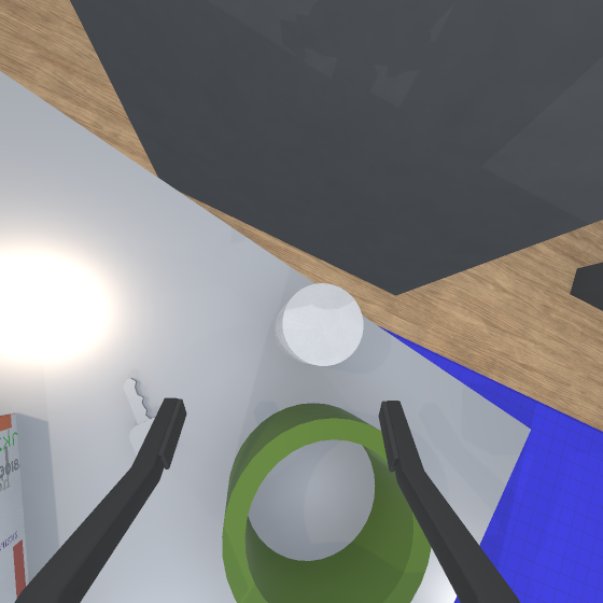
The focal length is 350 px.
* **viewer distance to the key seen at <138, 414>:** 18.7 cm
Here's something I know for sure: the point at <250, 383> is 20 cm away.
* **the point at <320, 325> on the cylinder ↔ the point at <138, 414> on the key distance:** 11 cm
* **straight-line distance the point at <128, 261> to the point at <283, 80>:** 39.8 cm
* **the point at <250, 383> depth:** 20 cm
